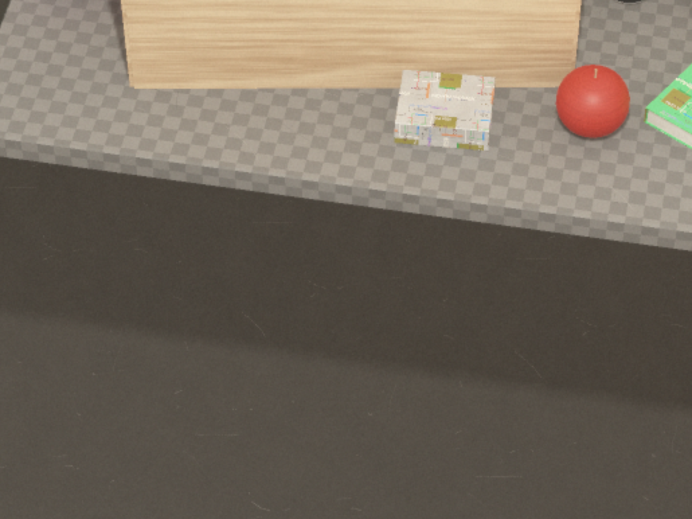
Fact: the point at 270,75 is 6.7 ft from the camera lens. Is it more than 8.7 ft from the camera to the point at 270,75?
No
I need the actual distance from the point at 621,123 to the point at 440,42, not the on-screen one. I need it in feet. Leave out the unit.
0.5
